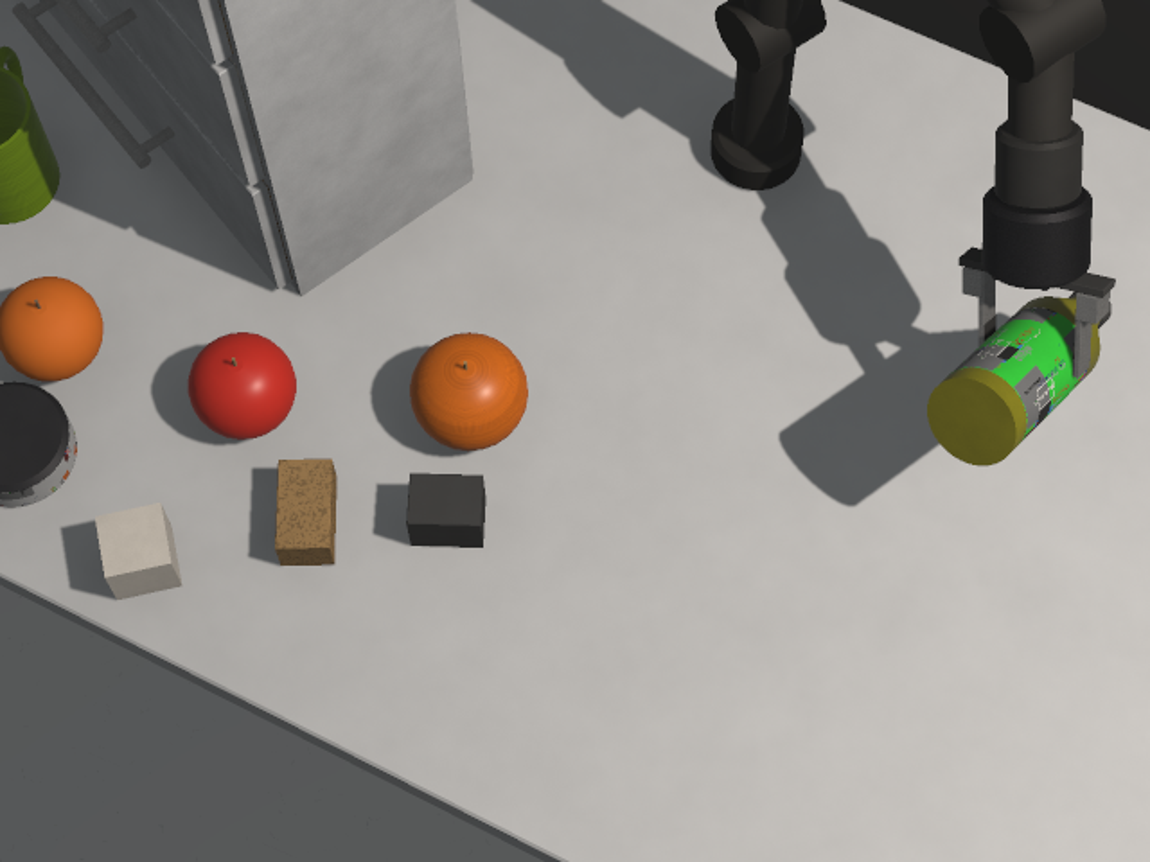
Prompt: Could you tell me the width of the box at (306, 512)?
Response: 0.04 metres

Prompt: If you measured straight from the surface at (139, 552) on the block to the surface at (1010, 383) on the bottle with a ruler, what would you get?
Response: 0.6 metres

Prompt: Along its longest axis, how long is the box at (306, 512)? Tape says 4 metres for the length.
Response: 4 metres can't be right. It looks like about 0.07 metres.

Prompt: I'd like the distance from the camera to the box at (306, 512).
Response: 1.67 metres

